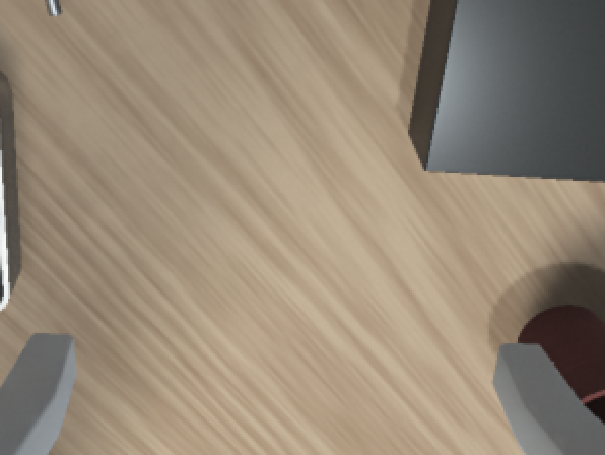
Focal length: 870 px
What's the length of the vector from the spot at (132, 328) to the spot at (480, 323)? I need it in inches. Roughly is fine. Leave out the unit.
8

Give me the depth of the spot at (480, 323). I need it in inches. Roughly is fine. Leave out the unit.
21

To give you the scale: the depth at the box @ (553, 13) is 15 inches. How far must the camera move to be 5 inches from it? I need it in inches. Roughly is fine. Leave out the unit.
10

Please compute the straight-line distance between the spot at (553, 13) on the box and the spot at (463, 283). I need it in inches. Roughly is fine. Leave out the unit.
7

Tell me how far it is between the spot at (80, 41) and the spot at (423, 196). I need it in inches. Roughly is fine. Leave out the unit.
8

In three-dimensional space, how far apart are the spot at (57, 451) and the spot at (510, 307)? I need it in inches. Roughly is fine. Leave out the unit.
12

